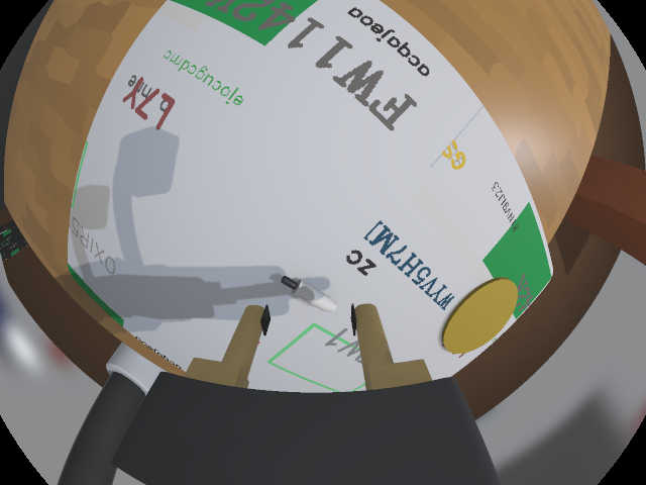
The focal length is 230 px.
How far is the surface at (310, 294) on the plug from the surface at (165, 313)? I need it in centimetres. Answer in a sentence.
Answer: It comes to 14 cm.
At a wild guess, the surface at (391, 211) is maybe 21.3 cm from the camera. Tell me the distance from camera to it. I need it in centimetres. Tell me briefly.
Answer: Around 13.9 cm.
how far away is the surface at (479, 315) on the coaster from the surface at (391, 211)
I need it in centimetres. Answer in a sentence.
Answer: I'd say 14.7 cm.
